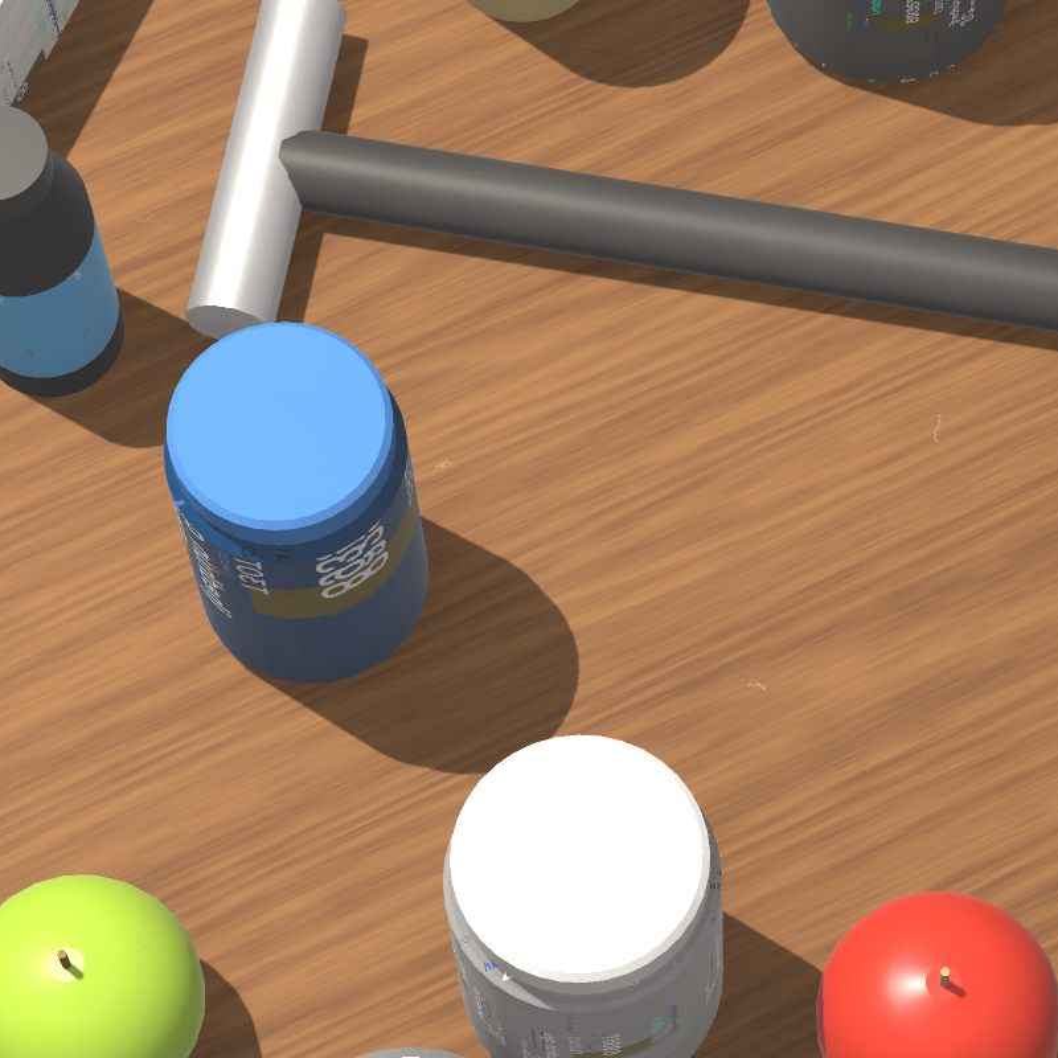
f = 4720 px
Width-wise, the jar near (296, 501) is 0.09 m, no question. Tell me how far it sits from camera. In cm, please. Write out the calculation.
Actual size = 9.0 cm (your figure)
Opposite edges: (181, 531), (413, 473)
Size in the image = sqrt((413 - 181)^2 + (531 - 473)^2) = 239 px
Distance from the camera = focal length * actual size / size in the image = 4720 * 9.0 / 239 = 177.7 cm
